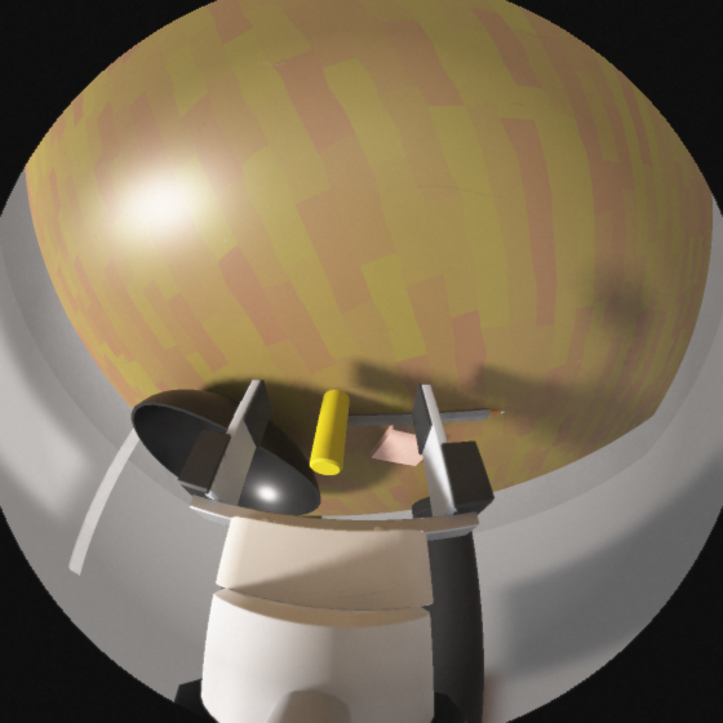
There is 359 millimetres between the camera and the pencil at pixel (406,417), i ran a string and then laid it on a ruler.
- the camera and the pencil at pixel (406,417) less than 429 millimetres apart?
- yes
